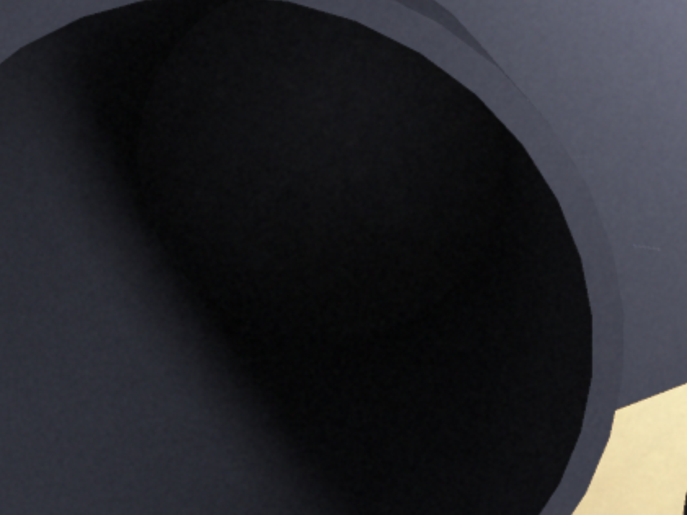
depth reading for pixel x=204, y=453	13.7 cm
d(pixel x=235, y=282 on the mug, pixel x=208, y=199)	1.8 cm
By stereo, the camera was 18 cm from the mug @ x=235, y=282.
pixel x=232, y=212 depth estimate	17.5 cm
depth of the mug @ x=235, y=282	18 cm
